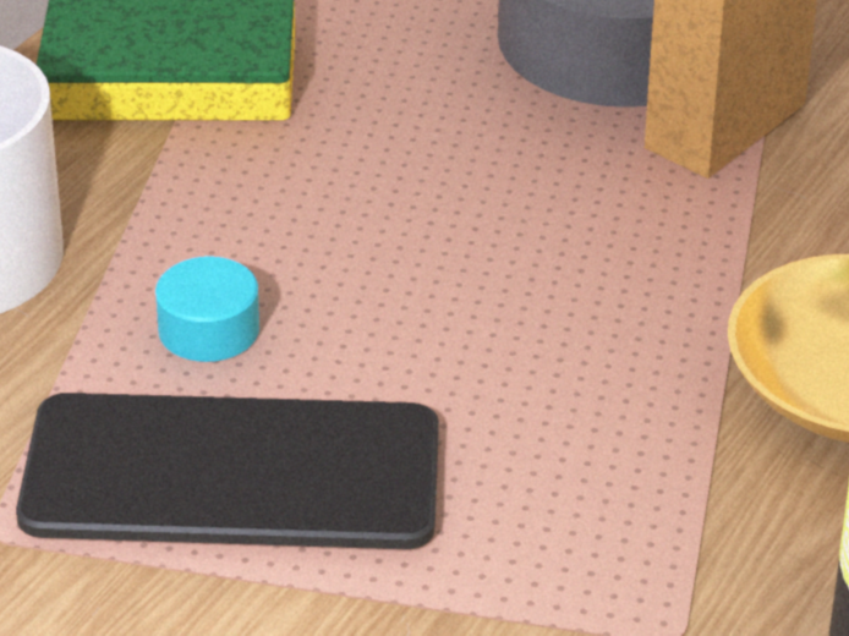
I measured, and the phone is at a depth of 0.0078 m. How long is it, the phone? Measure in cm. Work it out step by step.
0.0078 m can't be right, so I'll go by the picture.
Distance: about 101.8 cm
Edge pixels: (26, 463), (436, 476)
Size in pixels = sqrt((436 - 26)^2 + (476 - 463)^2) = 410 px
Focal length: about 2690 px
Real size = distance * size in pixels / focal length = 101.8 * 410 / 2690 = 15.5 cm
